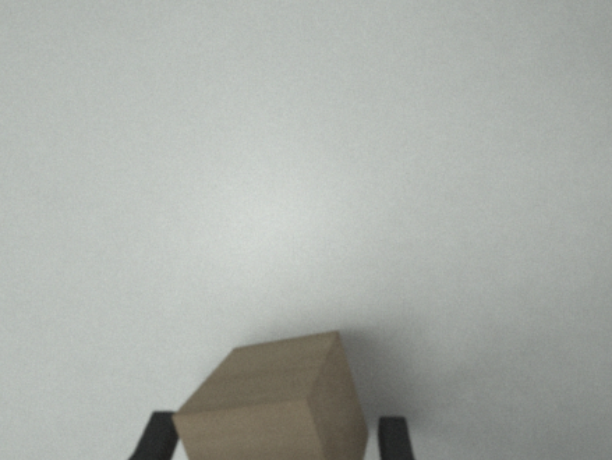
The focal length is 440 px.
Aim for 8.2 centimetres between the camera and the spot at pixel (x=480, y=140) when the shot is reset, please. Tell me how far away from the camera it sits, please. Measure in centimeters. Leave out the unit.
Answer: 10.1
